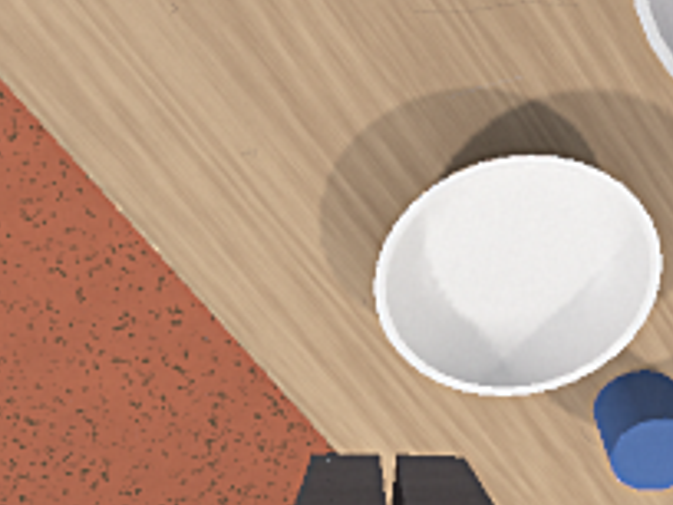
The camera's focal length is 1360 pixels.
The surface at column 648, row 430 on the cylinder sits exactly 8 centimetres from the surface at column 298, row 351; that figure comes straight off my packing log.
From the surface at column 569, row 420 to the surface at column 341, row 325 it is 6 centimetres.
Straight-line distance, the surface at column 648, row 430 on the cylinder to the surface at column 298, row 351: 8 centimetres.
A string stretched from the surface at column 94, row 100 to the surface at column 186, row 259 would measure 4 centimetres.
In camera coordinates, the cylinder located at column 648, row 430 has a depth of 31 centimetres.
